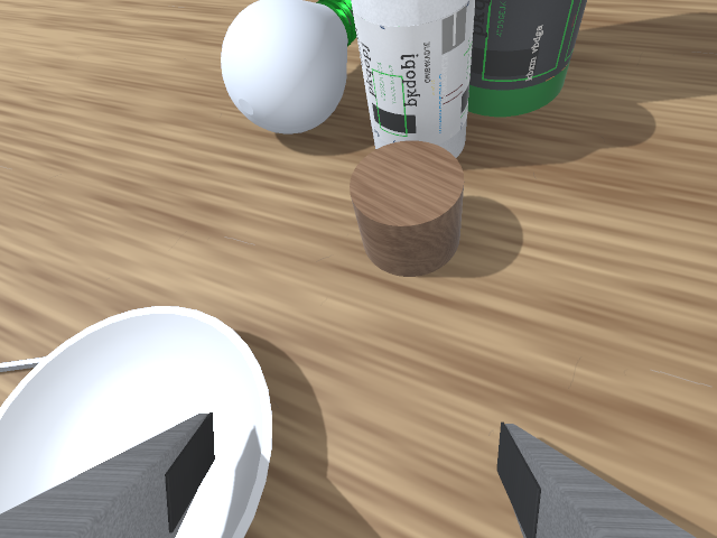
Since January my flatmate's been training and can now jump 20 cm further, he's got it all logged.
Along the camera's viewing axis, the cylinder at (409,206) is 14 cm out.
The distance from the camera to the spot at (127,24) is 32 cm.
